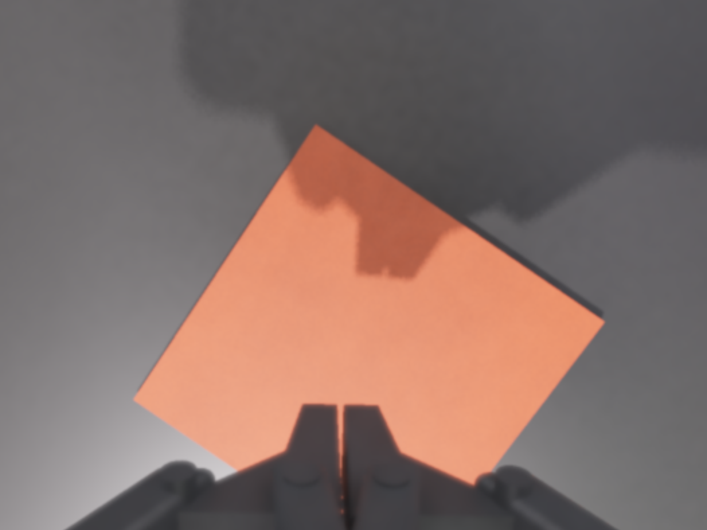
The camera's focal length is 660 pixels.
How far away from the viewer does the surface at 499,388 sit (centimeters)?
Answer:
14.2
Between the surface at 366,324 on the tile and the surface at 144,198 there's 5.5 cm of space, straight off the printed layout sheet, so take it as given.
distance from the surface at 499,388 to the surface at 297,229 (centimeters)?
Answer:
5.4
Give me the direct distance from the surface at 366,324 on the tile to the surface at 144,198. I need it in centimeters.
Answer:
5.5
